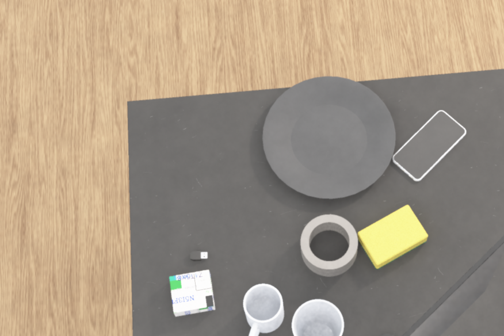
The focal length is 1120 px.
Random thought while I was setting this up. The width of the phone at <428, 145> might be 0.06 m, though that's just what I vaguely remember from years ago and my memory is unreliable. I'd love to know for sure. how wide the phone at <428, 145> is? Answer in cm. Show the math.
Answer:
Depth ≈ 220.8 cm
Edge pixels: (416, 132), (442, 158)
Size in pixels = √((442 − 416)² + (158 − 132)²) = 37 px
Physical size = depth × size in pixels ÷ focal length = 220.8 × 37 ÷ 1120 = 7.3 cm
